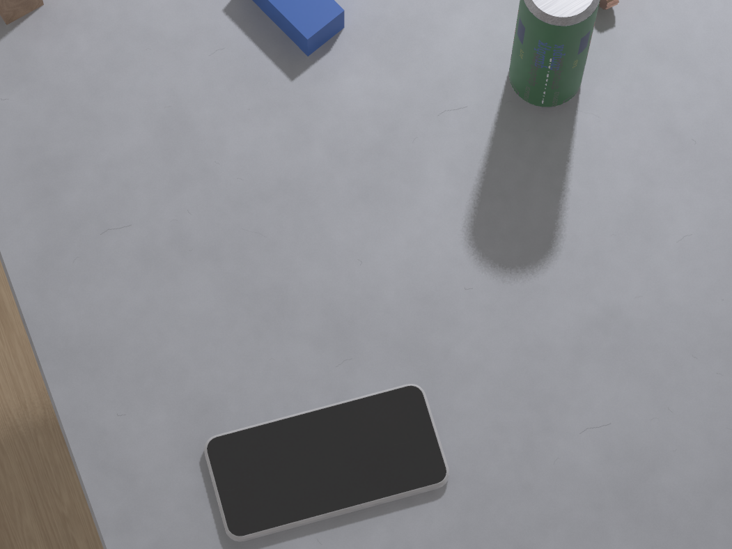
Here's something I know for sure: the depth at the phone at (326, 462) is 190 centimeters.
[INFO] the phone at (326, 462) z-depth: 190 centimeters
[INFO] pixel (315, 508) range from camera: 189 centimeters
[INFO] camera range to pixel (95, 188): 200 centimeters
